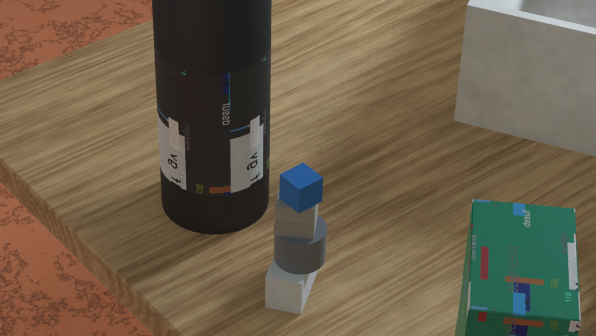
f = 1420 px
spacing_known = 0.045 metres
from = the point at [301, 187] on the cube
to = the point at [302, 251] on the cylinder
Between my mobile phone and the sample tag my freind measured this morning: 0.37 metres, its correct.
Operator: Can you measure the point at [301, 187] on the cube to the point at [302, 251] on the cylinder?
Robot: 0.045 metres.
